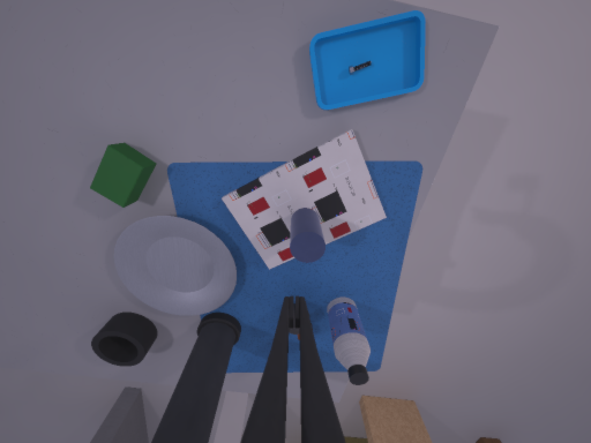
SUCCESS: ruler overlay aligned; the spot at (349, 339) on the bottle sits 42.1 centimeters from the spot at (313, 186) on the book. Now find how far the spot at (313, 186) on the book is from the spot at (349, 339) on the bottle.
42.1 centimeters.
